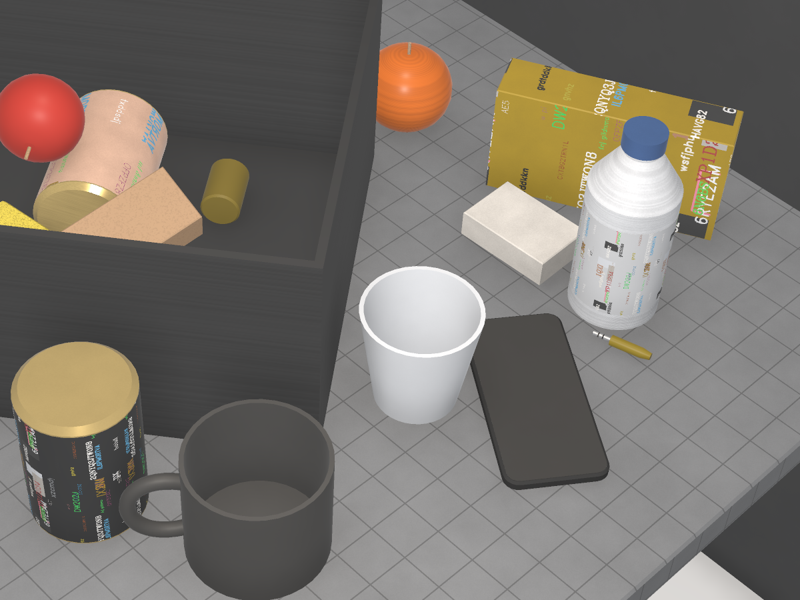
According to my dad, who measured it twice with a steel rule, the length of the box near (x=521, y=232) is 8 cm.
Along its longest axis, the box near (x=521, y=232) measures 8 cm.
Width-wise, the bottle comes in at 6 cm.
